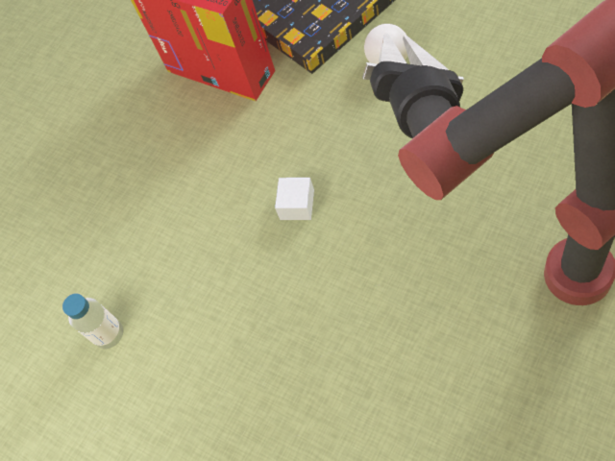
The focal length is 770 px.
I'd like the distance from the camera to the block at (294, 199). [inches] 41.9
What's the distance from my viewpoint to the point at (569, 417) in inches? 35.6
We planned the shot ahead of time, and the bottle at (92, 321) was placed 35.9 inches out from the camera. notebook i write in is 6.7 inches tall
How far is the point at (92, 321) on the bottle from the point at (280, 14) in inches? 20.9
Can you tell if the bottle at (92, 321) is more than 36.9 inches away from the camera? no
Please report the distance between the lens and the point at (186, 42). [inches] 41.9
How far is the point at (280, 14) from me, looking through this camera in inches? 45
